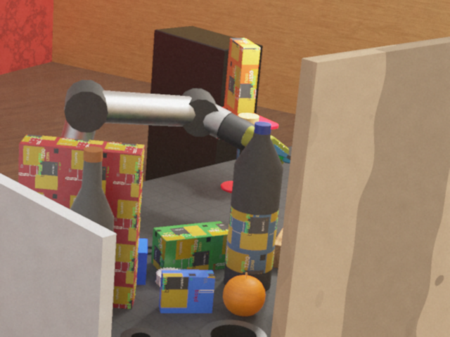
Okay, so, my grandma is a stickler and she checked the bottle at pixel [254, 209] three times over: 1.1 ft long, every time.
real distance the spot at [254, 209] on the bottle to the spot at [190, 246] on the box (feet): 0.7
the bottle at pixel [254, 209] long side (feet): 1.1
